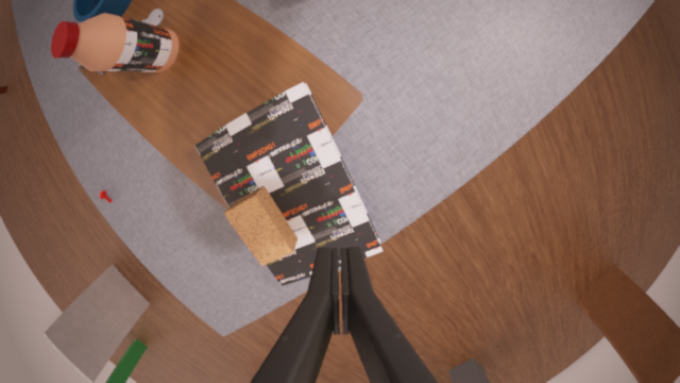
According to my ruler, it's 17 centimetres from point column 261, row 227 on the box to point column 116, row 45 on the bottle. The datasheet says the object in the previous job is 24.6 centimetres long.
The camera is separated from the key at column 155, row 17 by 16.1 centimetres.
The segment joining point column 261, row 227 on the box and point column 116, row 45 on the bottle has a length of 17 centimetres.
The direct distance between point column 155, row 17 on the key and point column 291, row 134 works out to 18 centimetres.
